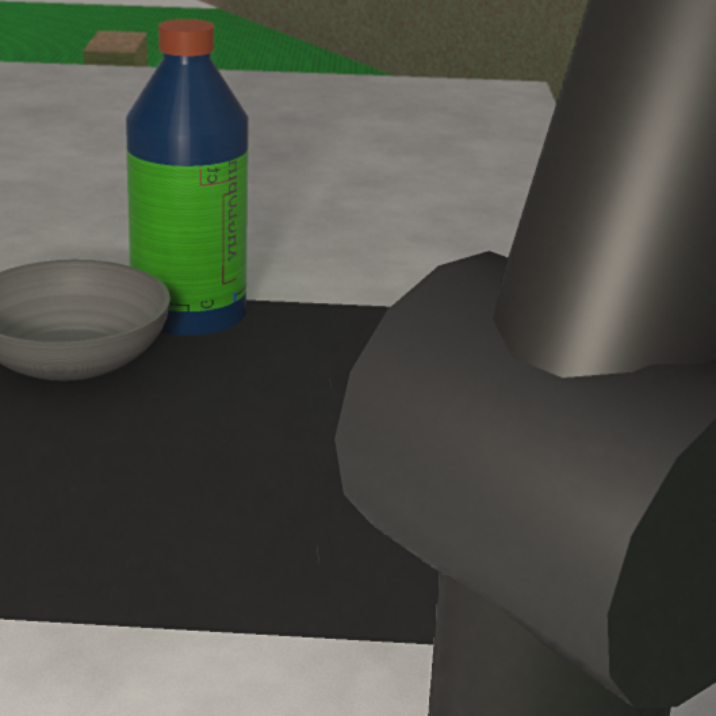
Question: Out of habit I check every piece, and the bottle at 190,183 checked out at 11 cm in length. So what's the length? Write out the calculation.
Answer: Actual span ≈ 11.0 cm (given)
So the length is 11.0 cm.
